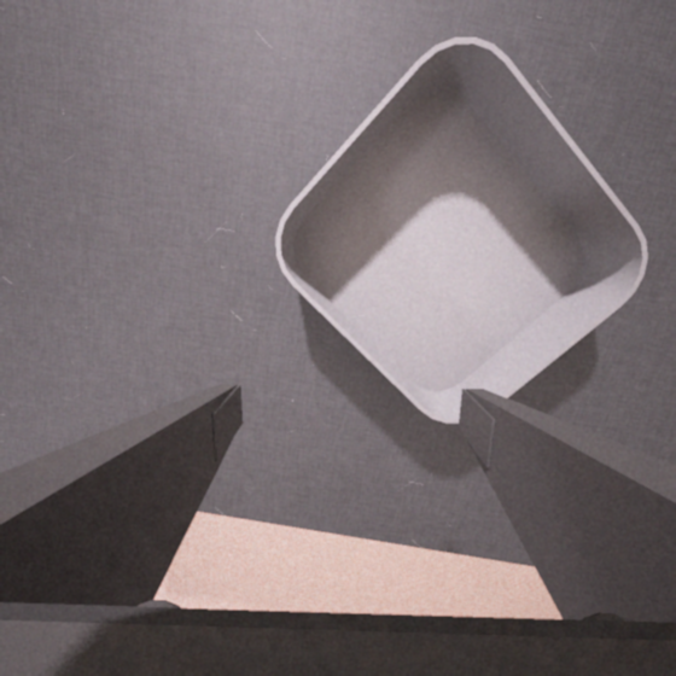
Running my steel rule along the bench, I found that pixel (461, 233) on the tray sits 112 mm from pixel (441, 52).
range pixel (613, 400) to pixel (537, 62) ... 274 mm
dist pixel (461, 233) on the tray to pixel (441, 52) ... 112 mm
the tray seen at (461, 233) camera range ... 250 mm
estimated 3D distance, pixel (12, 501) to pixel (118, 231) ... 271 mm
